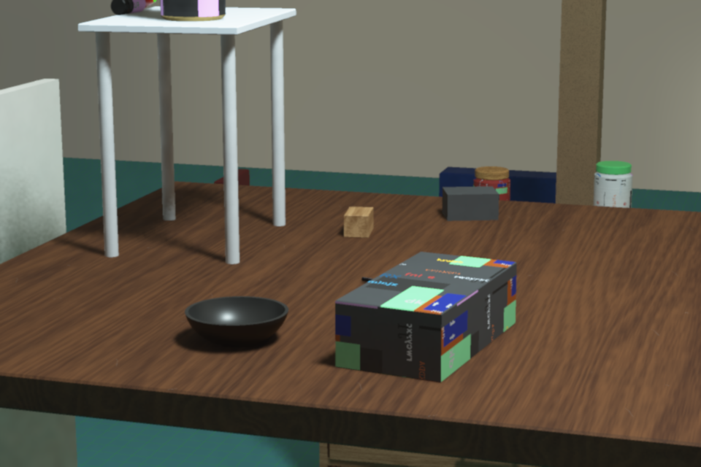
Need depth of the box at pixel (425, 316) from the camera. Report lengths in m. Approx. 1.13 meters.
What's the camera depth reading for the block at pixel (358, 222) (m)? Approx. 1.6 meters.
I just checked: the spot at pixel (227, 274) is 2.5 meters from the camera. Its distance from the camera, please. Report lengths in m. 2.5 meters.
